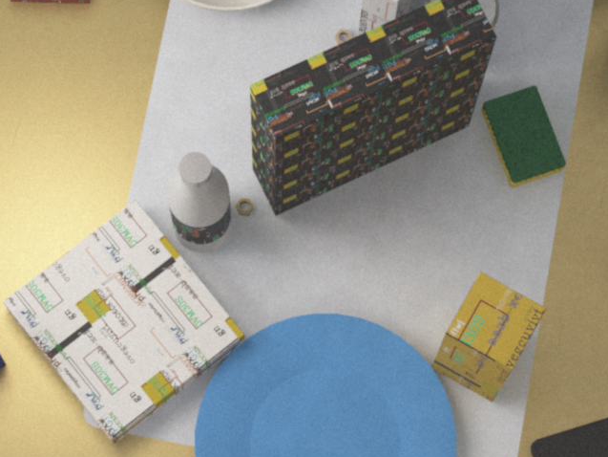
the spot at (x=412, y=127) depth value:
2.24 m
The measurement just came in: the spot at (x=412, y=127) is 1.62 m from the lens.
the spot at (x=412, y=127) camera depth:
1.62 m
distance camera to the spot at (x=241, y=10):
1.69 m
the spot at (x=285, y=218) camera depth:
1.68 m
